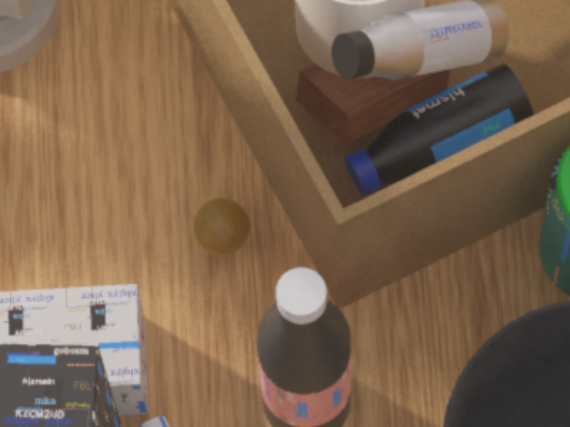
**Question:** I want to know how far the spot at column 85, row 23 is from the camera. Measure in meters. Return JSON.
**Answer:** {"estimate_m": 1.9}

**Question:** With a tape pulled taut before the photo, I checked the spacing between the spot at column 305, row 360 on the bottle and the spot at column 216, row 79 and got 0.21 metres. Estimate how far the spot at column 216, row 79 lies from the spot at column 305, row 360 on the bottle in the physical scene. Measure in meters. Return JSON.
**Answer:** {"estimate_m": 0.21}

